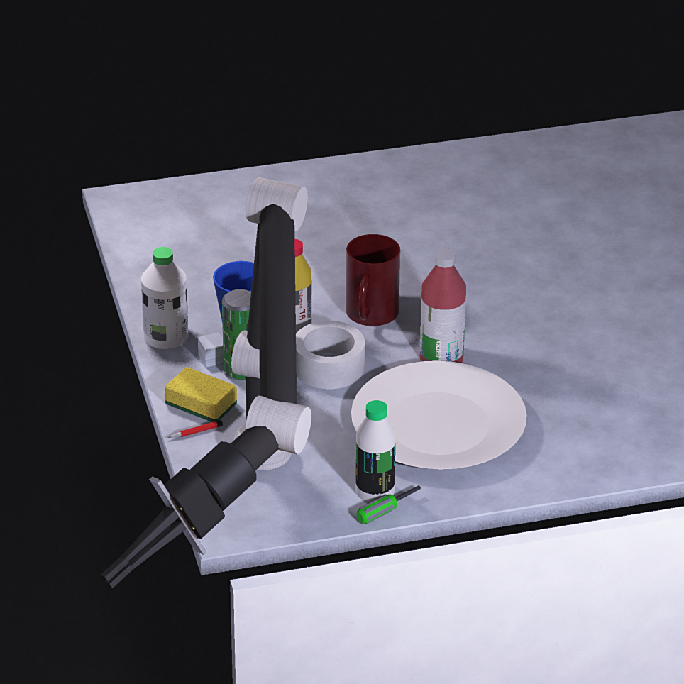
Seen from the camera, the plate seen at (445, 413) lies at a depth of 13.2 ft.
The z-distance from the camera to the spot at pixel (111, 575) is 11.2 ft.
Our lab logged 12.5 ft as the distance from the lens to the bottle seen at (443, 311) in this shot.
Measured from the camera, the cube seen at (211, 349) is 12.7 ft away.
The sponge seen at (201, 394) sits 12.4 ft from the camera.
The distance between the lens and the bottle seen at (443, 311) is 12.5 ft.
